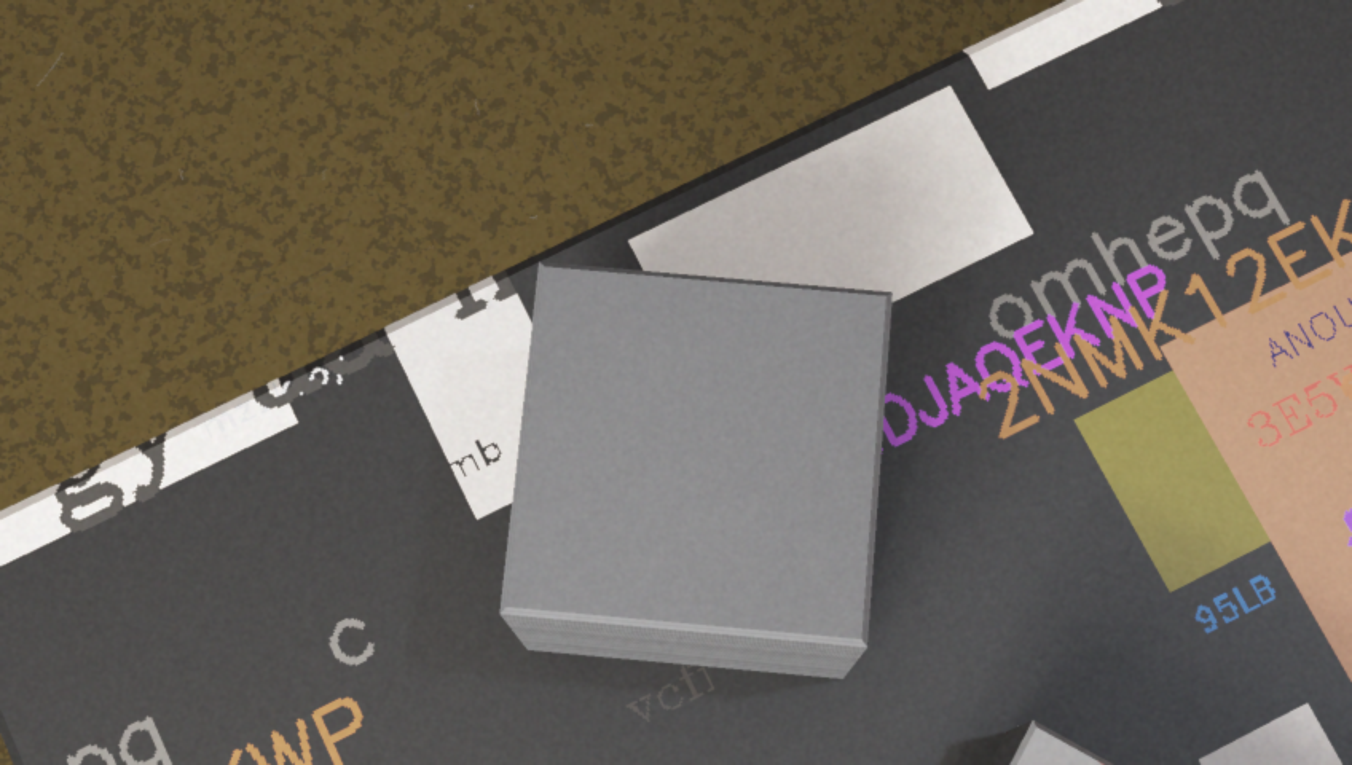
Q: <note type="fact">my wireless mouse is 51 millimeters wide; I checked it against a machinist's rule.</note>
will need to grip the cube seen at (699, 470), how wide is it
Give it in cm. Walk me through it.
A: Distance ≈ 28.3 cm
Edges: (519, 453), (877, 486)
Size in the image = √((877 - 519)² + (486 - 453)²) = 360 px
Focal length ≈ 2070 px
Actual size = distance × size in the image / focal length = 28.3 × 360 / 2070 = 4.9 cm
